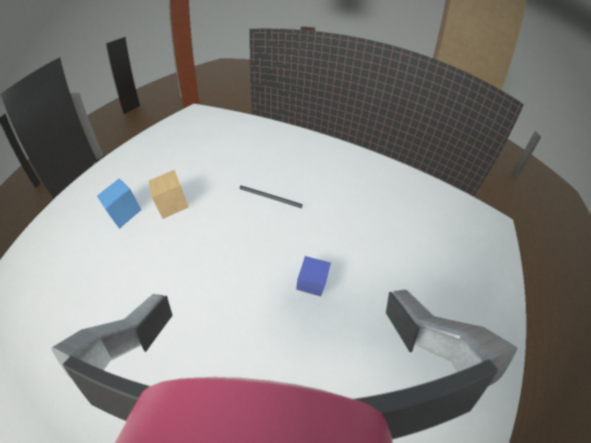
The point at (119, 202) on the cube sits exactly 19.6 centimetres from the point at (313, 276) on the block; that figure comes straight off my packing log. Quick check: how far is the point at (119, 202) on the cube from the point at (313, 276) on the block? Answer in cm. Straight line: 19.6 centimetres.
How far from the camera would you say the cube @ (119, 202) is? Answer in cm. Depth: 18.4 centimetres.
